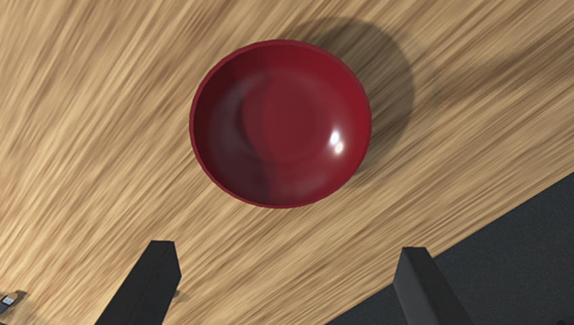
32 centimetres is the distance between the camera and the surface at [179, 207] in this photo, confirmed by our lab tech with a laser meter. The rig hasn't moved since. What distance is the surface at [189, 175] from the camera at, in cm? The camera is 30 centimetres from the surface at [189, 175].
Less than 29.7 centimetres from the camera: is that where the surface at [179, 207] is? no
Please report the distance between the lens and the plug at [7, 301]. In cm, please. 37.1 centimetres.
